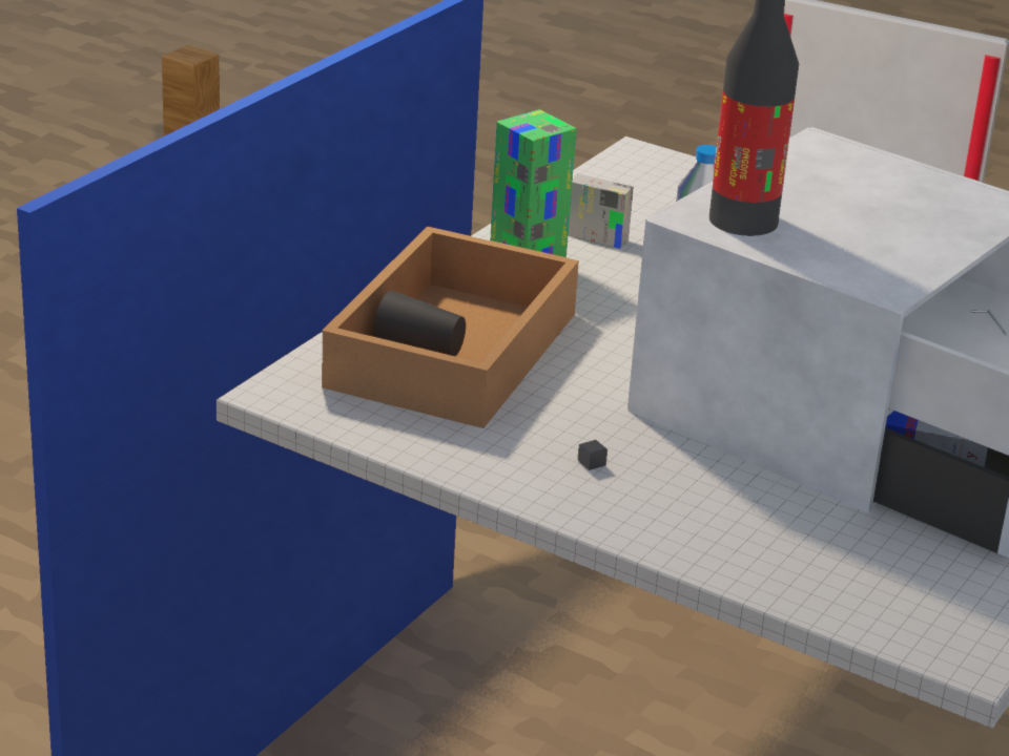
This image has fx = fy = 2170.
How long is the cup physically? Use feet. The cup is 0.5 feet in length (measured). 0.5 feet
